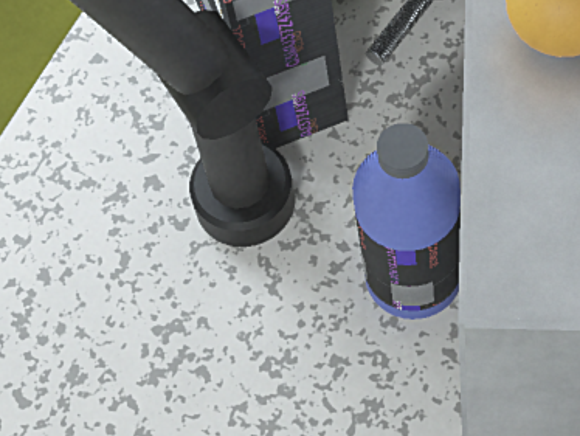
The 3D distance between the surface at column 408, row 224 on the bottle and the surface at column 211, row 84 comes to 14.4 centimetres.
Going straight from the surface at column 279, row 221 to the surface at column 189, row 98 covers 18.1 centimetres.
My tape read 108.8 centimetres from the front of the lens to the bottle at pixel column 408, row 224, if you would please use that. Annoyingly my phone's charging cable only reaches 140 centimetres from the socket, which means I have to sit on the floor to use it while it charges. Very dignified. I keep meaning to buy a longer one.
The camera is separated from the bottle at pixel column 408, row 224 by 108.8 centimetres.
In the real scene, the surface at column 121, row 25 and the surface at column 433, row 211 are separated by 23.8 centimetres, point to point.
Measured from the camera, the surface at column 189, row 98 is 107.4 centimetres away.
